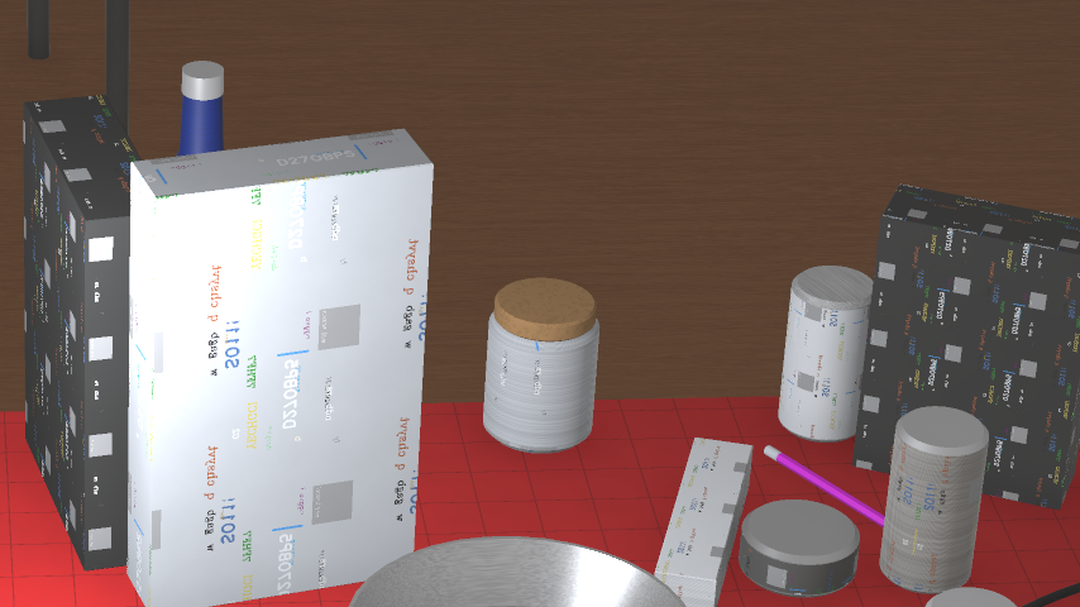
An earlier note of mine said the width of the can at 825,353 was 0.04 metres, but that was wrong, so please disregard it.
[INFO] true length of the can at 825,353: 0.13 metres.
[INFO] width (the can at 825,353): 0.06 metres.
